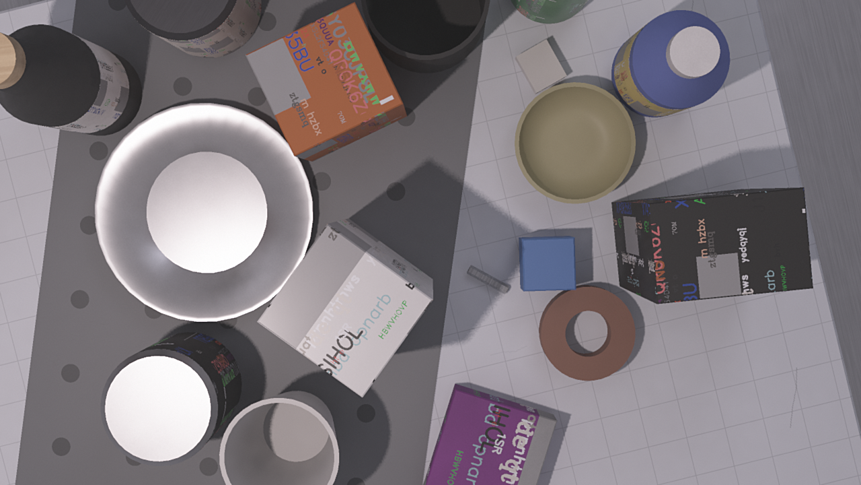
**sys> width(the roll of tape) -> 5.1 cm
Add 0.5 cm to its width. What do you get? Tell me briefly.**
That comes to 5.6 cm.

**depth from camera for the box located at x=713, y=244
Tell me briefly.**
The camera sees the box located at x=713, y=244 at a depth of 57.6 cm.

